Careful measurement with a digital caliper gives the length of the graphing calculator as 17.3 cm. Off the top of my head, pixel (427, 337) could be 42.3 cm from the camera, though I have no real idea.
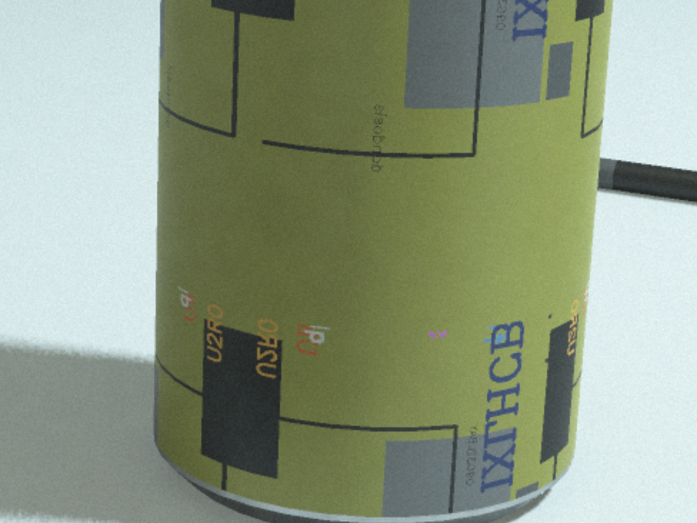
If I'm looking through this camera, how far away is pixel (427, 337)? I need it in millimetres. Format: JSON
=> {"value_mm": 268}
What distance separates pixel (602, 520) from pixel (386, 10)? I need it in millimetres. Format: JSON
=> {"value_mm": 86}
